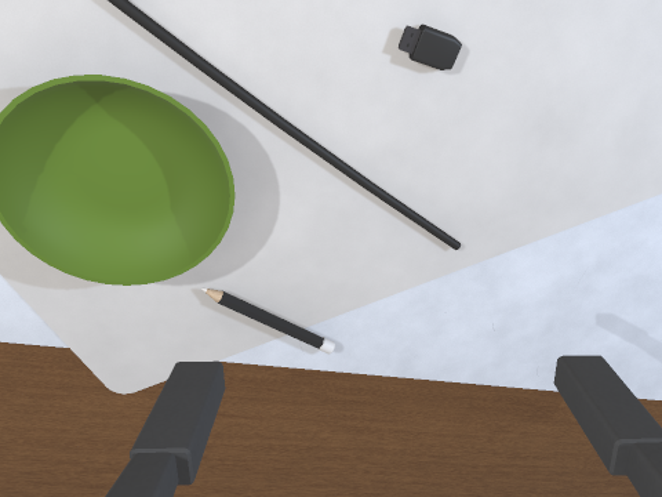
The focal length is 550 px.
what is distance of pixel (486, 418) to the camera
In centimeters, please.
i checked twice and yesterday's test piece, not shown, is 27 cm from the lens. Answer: 172 cm.
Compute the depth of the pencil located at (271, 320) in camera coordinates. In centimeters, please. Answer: 42.7 cm.
